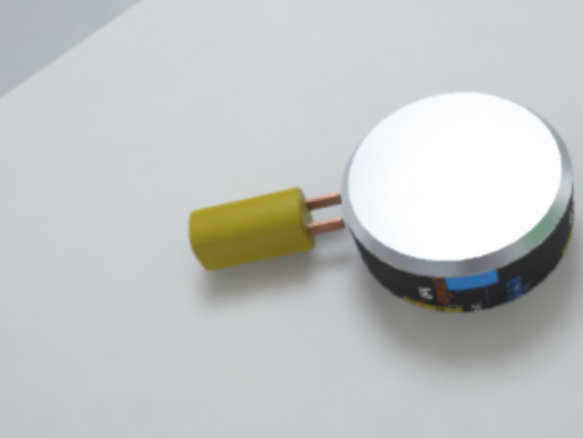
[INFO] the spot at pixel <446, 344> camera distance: 11.1 in
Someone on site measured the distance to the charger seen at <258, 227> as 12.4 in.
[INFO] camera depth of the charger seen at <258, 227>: 12.4 in
